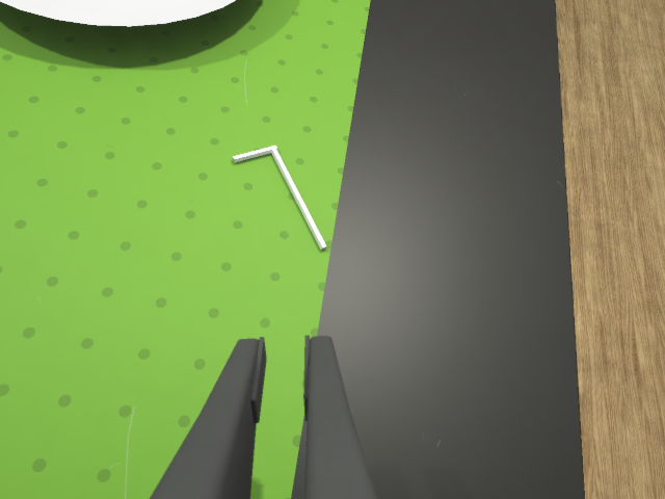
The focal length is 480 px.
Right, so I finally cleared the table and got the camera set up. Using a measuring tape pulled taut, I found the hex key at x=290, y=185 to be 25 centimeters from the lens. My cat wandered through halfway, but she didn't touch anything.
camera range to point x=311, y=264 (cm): 23.5
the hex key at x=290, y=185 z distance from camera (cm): 25
